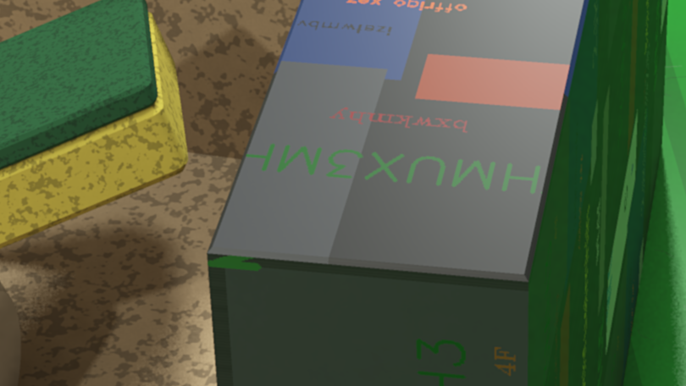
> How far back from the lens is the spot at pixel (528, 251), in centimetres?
45.3 cm
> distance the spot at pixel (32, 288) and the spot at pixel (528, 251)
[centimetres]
31.7 cm
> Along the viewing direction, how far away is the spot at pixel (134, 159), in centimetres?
64.8 cm
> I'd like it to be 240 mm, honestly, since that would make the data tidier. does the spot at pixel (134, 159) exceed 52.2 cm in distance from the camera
Yes
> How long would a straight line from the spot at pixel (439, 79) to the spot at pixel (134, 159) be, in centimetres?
16.7 cm
